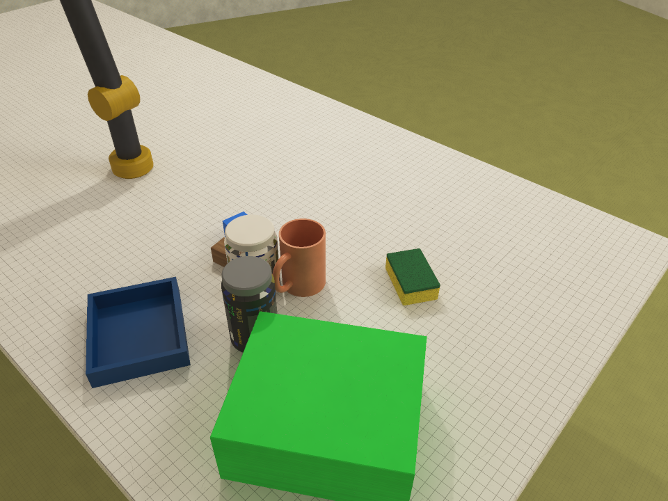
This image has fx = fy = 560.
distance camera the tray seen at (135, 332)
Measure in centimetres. The tray seen at (135, 332) has a depth from the camera of 79.9 cm.
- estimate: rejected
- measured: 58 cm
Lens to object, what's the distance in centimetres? Measured from the camera, the tray seen at (135, 332) is 58 cm away.
